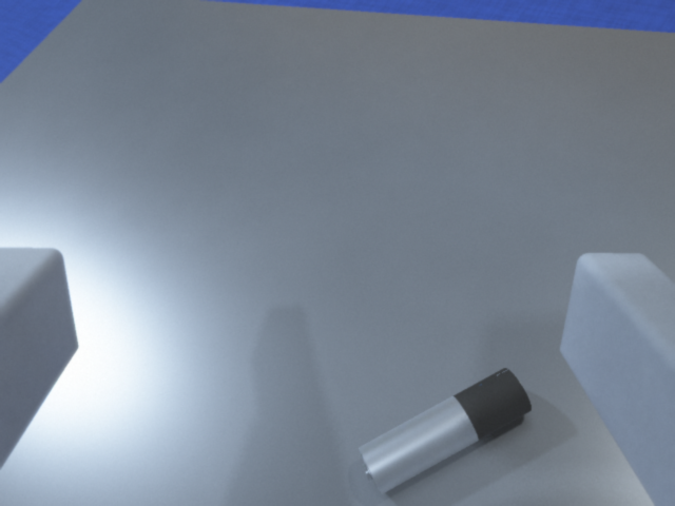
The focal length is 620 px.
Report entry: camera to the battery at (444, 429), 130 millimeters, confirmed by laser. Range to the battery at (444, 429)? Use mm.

130 millimeters.

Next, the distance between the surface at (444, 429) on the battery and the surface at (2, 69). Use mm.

254 millimeters.

